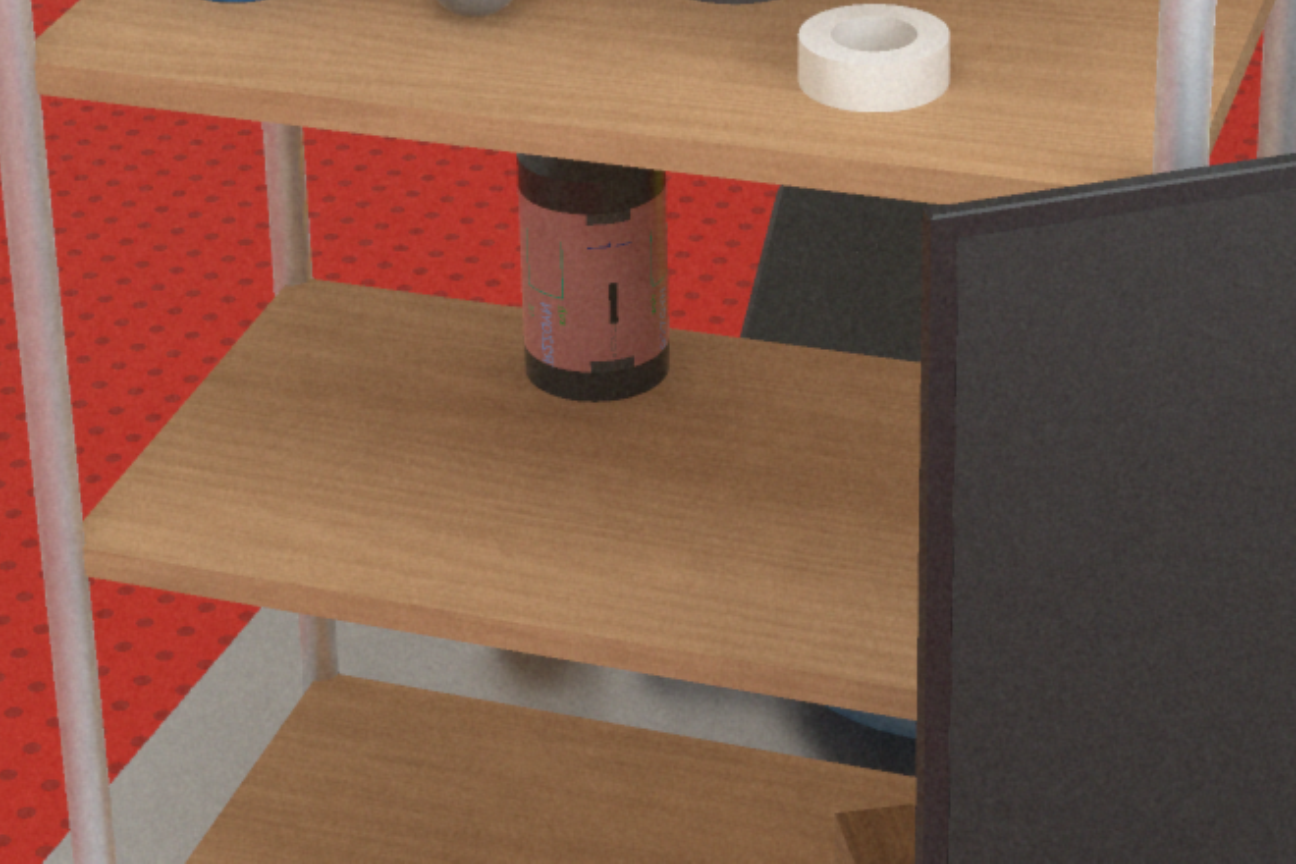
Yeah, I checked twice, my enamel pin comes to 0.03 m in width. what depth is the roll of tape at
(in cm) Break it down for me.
Actual size ≈ 5.4 cm
Edge pixels: (800, 57), (949, 57)
Apparent size = 949 − 800 = 149 px
Focal length ≈ 3680 px
Distance from the camera = focal length × actual size ÷ apparent size = 3680 × 5.4 ÷ 149 = 133.4 cm
